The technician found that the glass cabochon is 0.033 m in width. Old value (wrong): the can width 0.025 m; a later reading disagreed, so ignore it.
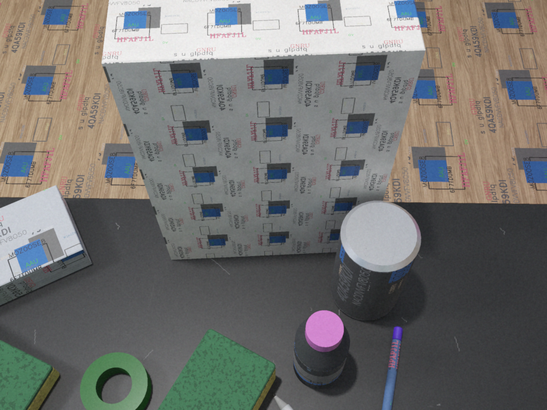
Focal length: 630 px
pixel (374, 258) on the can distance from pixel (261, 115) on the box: 0.152 m
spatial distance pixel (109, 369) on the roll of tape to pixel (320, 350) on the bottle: 0.2 m
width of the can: 0.064 m
